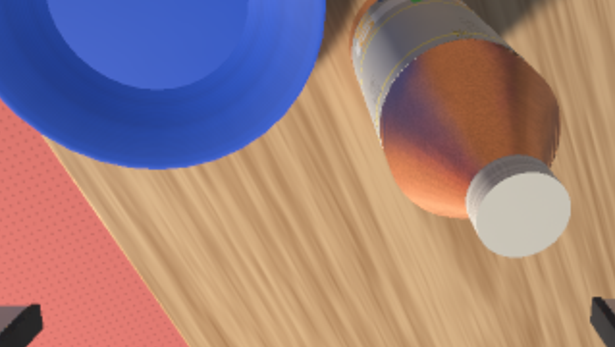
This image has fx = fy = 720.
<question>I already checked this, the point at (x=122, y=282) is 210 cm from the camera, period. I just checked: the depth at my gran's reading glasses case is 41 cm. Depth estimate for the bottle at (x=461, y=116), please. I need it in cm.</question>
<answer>Approx. 32.4 cm.</answer>
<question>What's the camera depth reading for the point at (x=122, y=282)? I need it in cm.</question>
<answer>210 cm.</answer>
